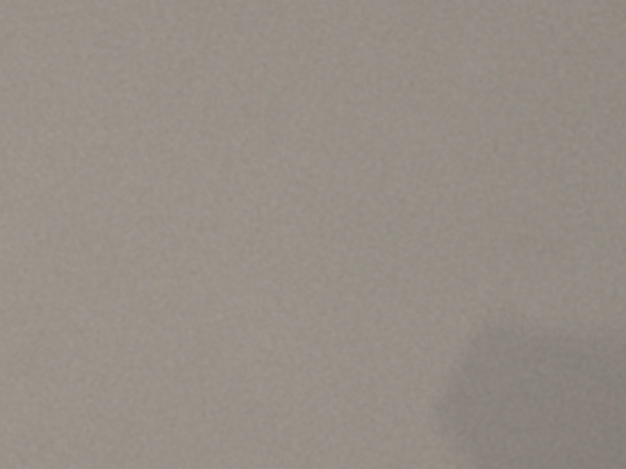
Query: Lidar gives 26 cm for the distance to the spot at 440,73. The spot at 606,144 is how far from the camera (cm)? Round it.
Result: 25
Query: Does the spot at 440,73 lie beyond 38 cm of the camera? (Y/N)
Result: N
